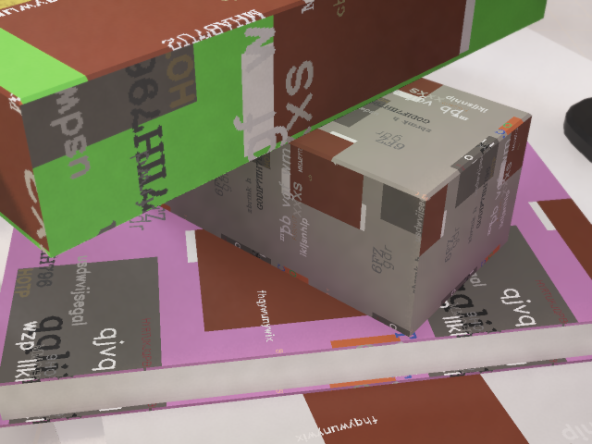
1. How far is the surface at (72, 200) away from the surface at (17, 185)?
Measured in 3D, the distance from the surface at (72, 200) to the surface at (17, 185) is 1.2 centimeters.
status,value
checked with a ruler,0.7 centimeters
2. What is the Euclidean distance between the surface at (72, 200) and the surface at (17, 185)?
The 3D distance between the surface at (72, 200) and the surface at (17, 185) comes to 0.7 centimeters.
